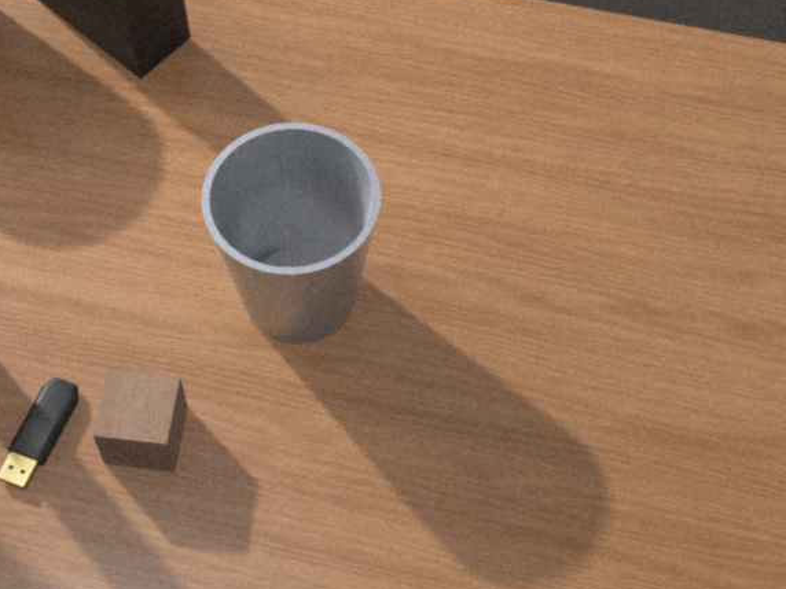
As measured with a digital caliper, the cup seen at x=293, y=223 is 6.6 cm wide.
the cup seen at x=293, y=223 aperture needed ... 6.6 cm
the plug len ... 4.8 cm
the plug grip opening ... 1.6 cm
